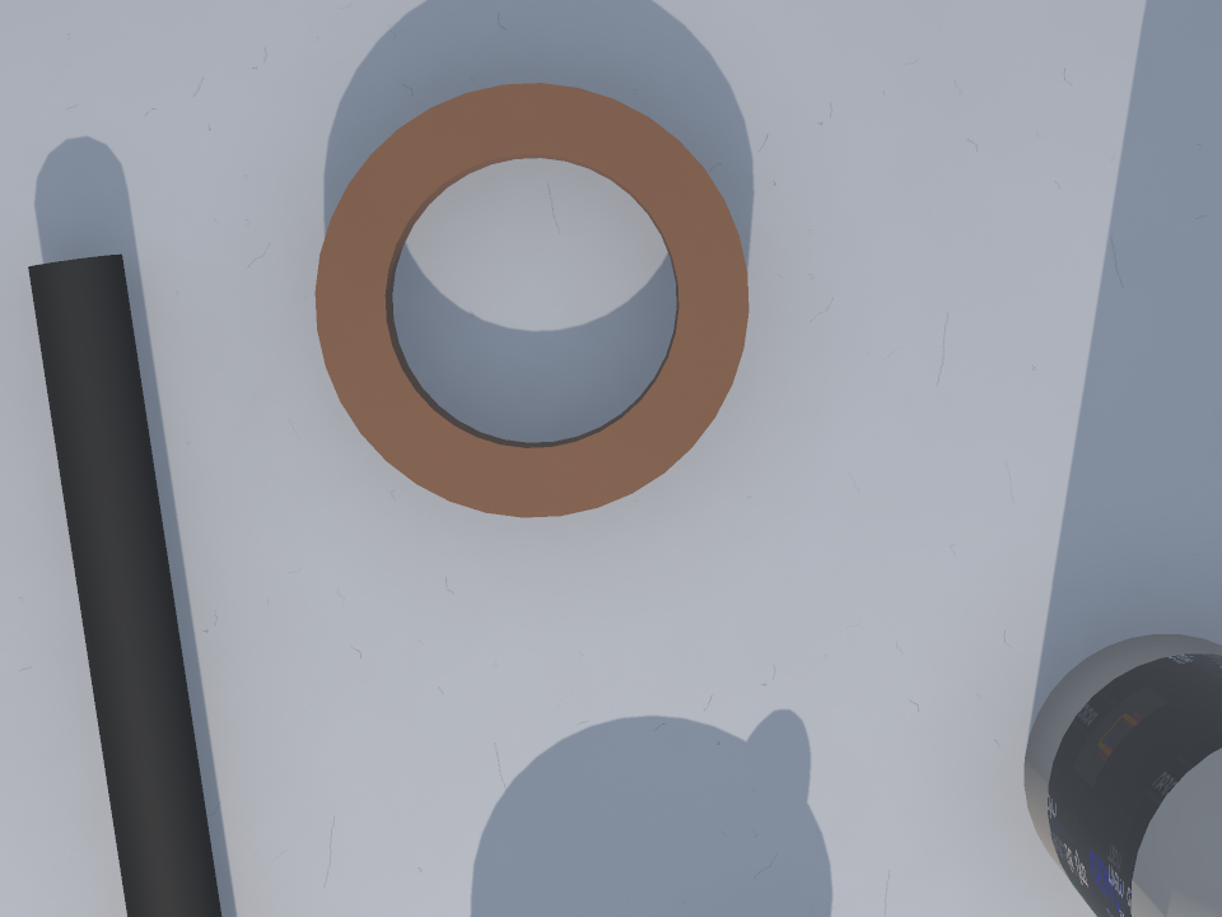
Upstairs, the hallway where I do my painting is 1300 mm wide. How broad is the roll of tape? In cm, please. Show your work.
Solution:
Distance from the camera ~ 69.9 cm
Edges: (316, 300), (747, 300)
Apparent size = 747 - 316 = 431 px
Focal length ~ 2700 px
True size = distance from the camera * apparent size / focal length = 69.9 * 431 / 2700 = 11.2 cm
